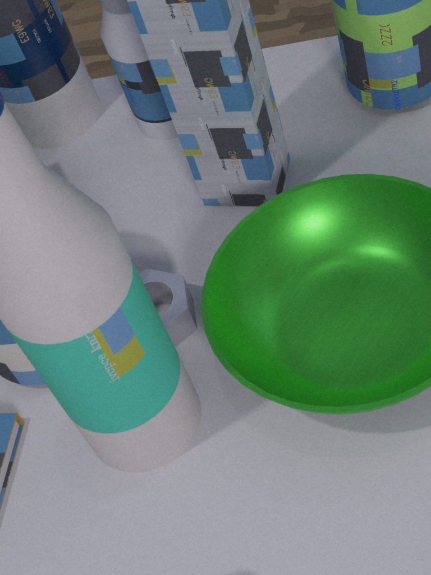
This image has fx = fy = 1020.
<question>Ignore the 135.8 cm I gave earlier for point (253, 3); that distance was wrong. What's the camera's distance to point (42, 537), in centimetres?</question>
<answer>49.2 cm.</answer>
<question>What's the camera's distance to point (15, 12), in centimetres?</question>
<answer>58.1 cm.</answer>
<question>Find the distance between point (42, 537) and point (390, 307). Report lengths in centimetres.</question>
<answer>20.6 cm.</answer>
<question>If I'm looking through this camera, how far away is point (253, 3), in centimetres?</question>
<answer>186.4 cm.</answer>
